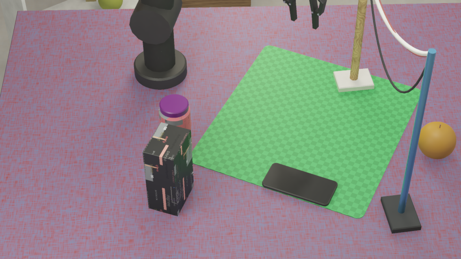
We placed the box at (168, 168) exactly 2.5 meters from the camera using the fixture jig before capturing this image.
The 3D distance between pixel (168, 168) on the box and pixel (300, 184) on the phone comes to 0.43 meters.
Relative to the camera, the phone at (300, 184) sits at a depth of 2.72 meters.
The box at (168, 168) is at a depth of 2.5 meters.
